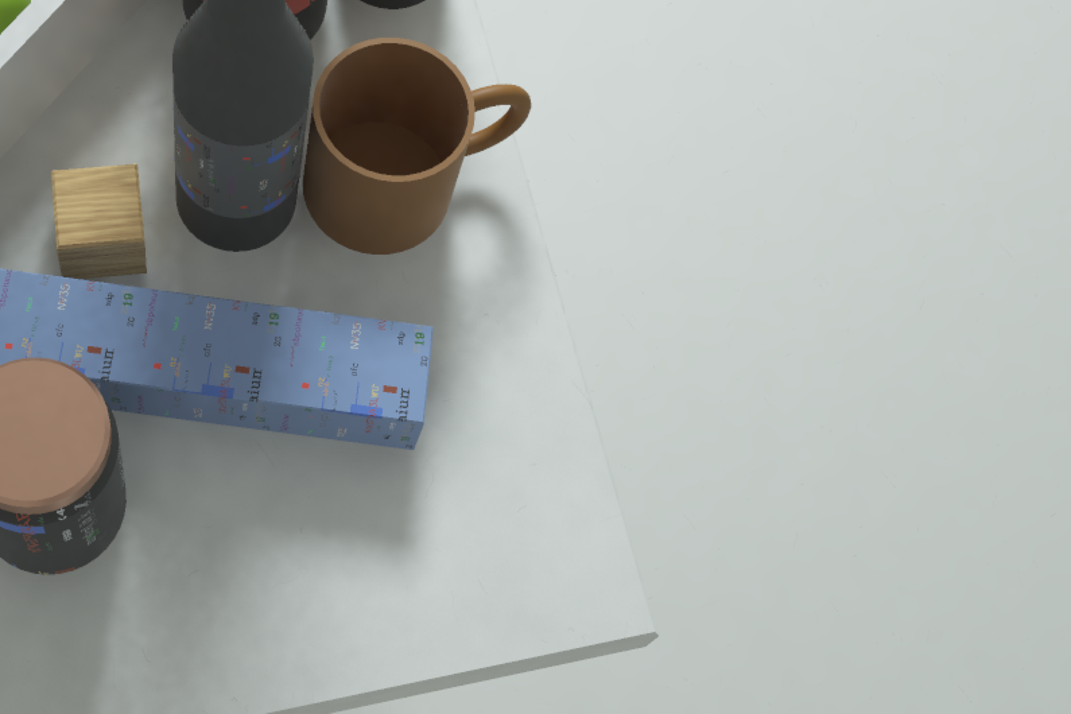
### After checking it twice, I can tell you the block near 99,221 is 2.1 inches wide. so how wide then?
2.1 inches

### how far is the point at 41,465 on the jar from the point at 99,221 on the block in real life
Roughly 8.3 inches

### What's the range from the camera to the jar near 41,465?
Roughly 36.2 inches

